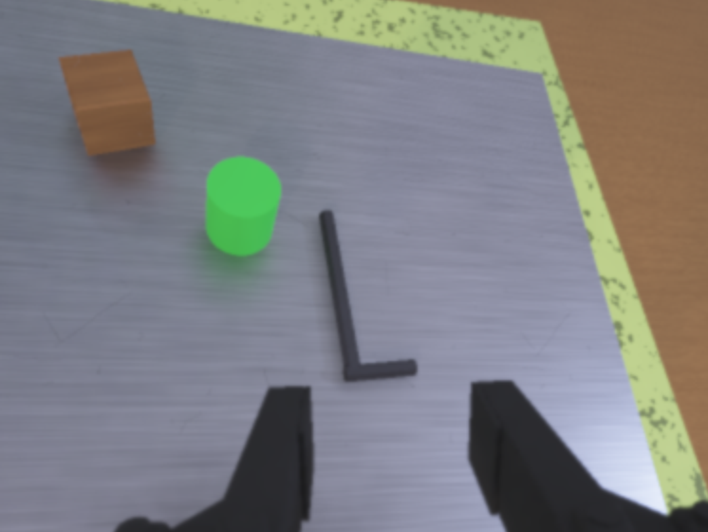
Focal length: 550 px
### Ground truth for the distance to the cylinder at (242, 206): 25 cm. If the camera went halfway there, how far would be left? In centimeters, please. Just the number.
12.5

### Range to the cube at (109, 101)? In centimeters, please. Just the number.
26

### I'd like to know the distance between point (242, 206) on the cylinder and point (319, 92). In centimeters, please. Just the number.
12.7

